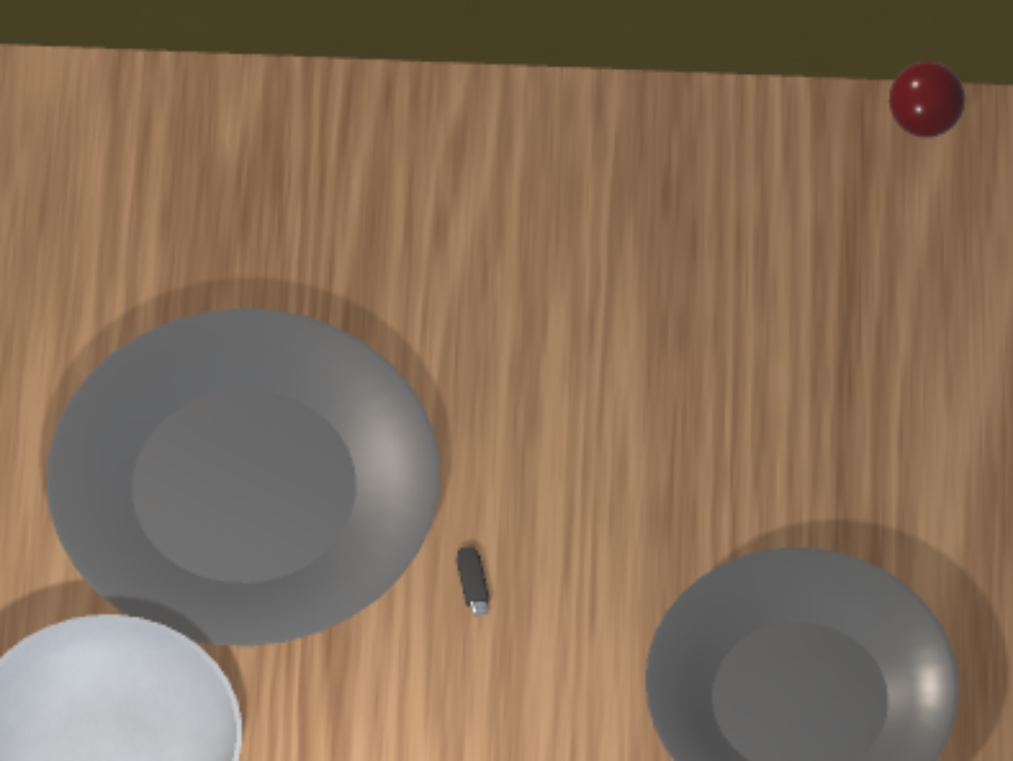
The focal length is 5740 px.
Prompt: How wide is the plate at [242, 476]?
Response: It's about 0.21 m across.

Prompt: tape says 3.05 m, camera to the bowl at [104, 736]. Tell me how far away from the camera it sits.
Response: 3.05 m.

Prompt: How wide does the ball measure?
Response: 0.04 m wide.

